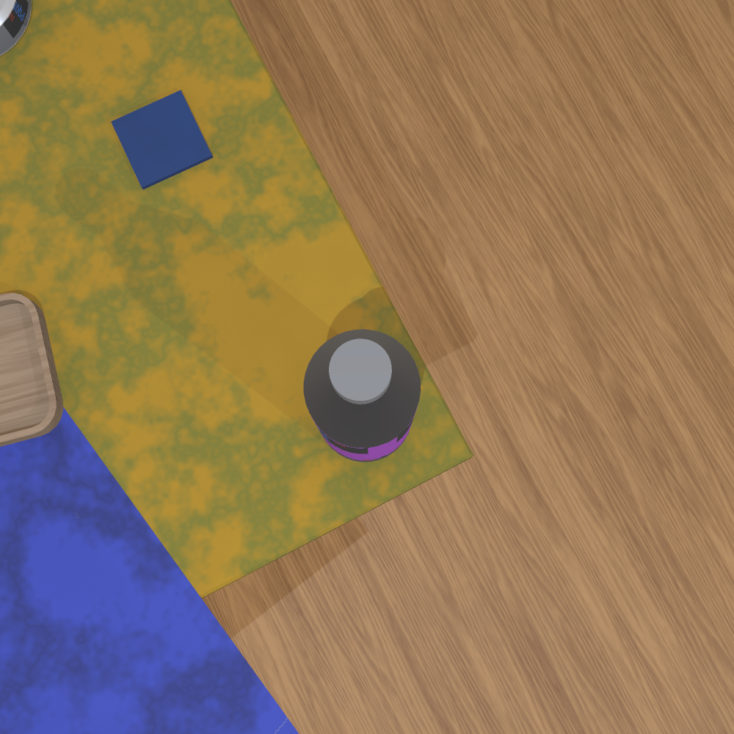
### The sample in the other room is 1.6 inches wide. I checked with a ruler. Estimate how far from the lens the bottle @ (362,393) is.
18.5 inches

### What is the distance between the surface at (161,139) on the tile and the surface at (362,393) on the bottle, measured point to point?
12.1 inches

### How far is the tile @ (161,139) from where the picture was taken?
26.9 inches

